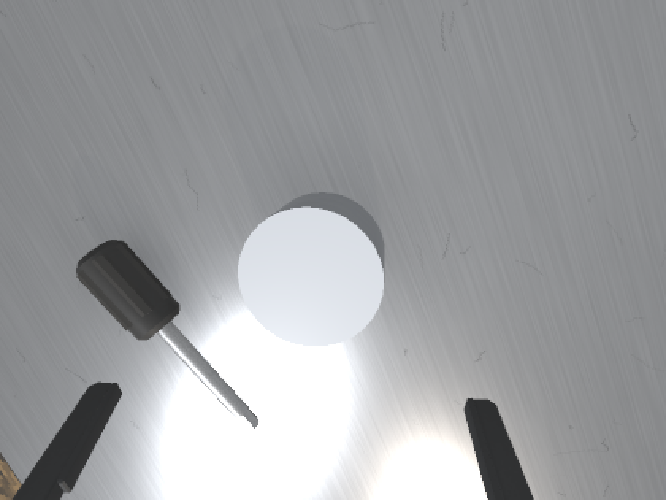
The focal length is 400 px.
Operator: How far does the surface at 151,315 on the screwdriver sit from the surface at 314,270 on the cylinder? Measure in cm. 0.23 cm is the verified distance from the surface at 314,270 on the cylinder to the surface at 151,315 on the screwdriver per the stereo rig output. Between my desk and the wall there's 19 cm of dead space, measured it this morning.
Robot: It looks closer to 8.9 cm, so I'd double-check that 0.23 cm.
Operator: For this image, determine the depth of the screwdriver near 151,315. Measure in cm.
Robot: That's 19.3 cm.
